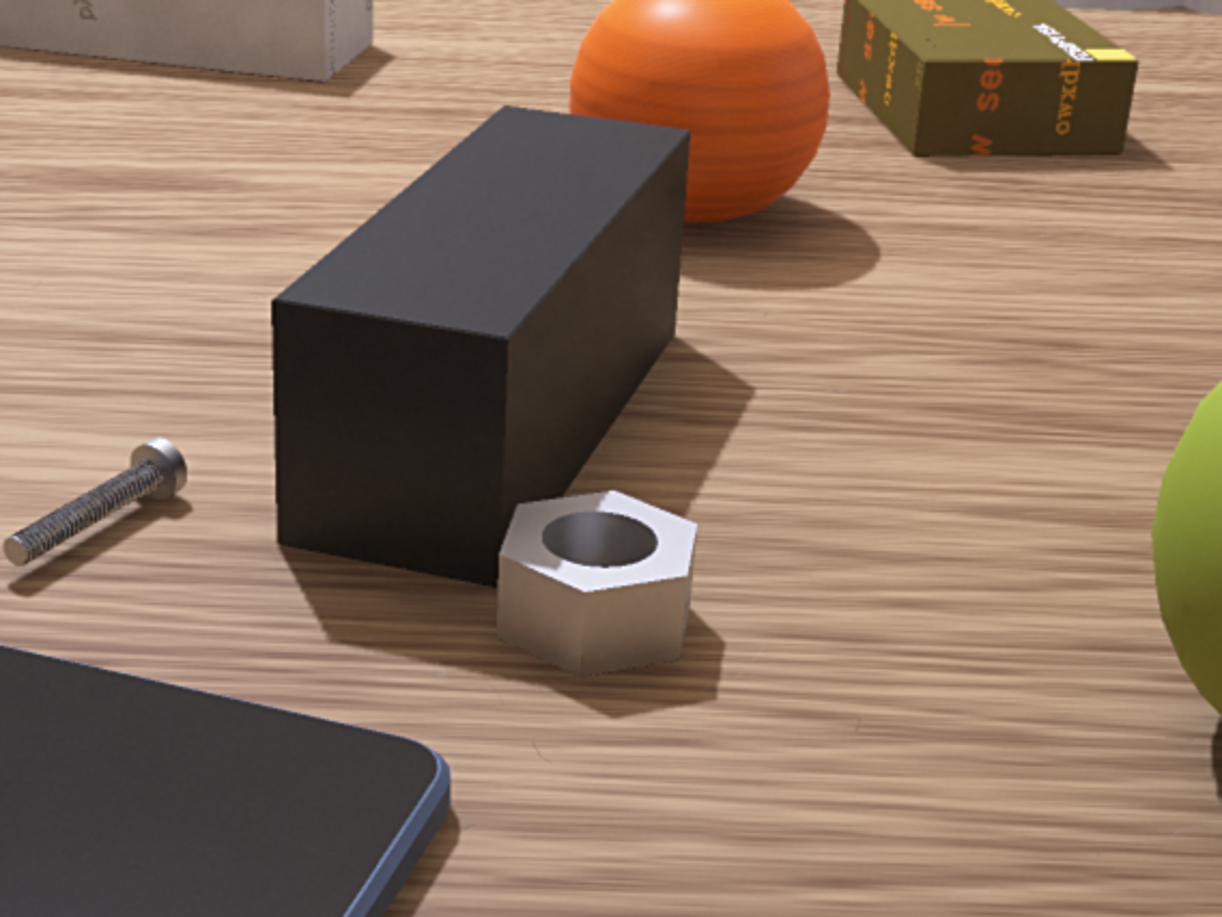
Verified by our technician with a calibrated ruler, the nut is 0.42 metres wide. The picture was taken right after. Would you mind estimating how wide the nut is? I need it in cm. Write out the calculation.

0.42 metres can't be right, so I'll go by the picture.
Distance from the camera ≈ 34.7 cm
Edges: (500, 575), (688, 592)
Apparent span = √((688 - 500)² + (592 - 575)²) = 189 px
Focal length ≈ 2050 px
True span = distance from the camera × apparent span / focal length = 34.7 × 189 / 2050 = 3.2 cm
